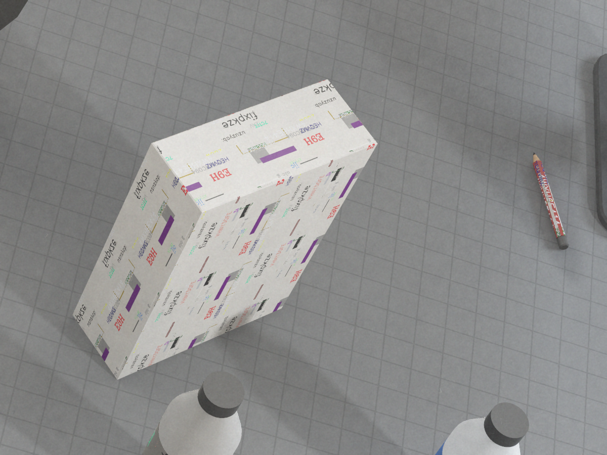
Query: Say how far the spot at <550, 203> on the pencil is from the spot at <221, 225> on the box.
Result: roughly 0.47 metres
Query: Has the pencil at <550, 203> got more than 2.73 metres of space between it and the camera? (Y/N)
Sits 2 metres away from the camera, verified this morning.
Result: N.
